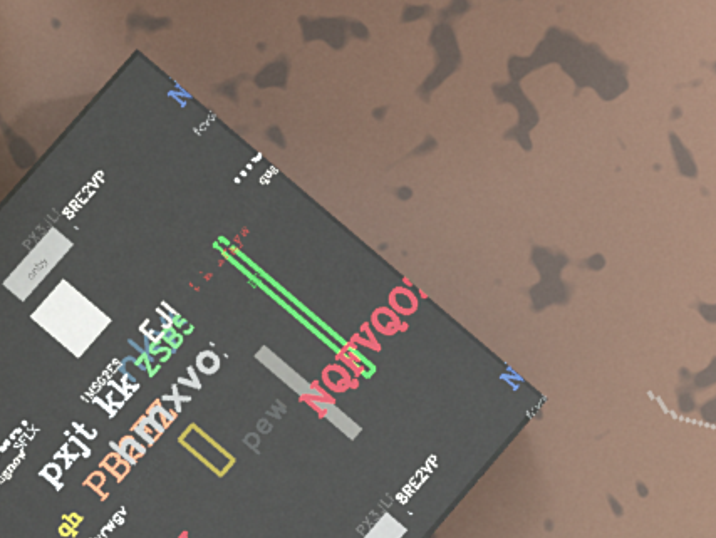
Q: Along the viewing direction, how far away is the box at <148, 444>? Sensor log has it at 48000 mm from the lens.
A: That 48000 mm doesn't fit this picture. I'd estimate 721 mm.
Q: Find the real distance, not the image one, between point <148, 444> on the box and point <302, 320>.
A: 27 mm
